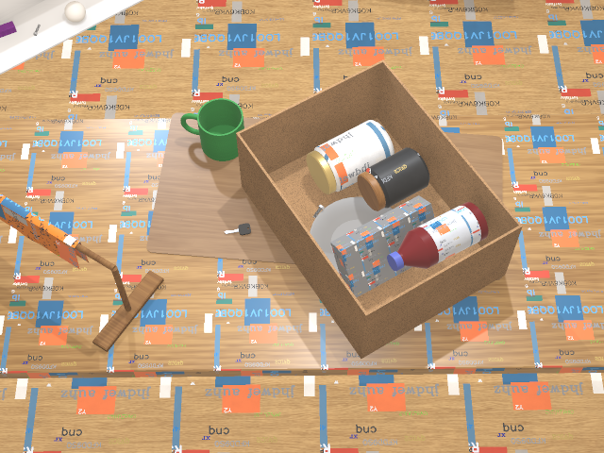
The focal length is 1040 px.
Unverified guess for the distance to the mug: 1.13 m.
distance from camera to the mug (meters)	1.96
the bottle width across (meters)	0.07
